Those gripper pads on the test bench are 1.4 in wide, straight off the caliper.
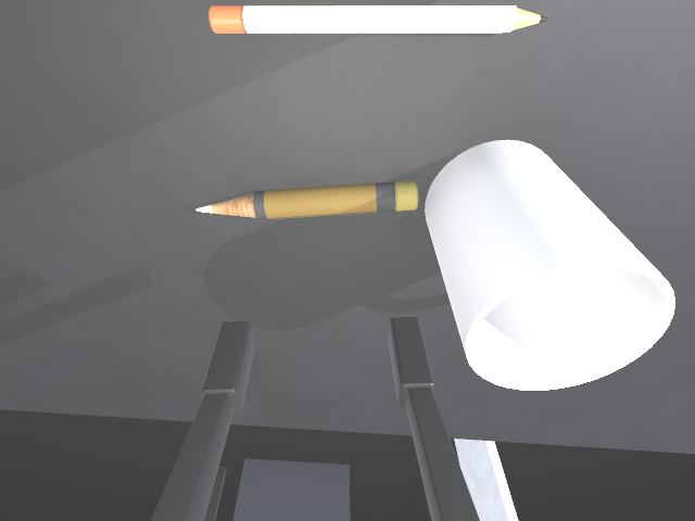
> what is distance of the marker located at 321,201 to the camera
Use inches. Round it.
8
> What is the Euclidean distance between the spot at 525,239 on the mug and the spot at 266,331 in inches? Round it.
8
